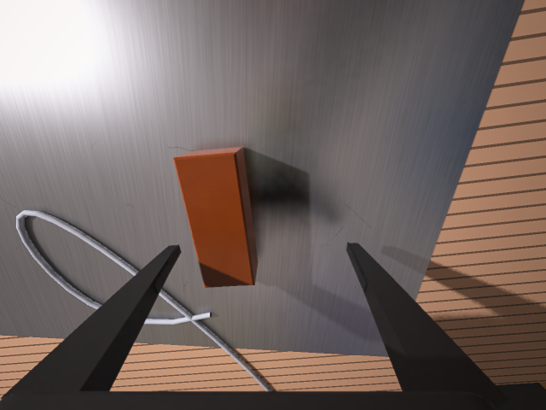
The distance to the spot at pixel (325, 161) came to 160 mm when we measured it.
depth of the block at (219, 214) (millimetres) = 142
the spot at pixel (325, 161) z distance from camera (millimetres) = 160
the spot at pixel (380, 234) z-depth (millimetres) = 180
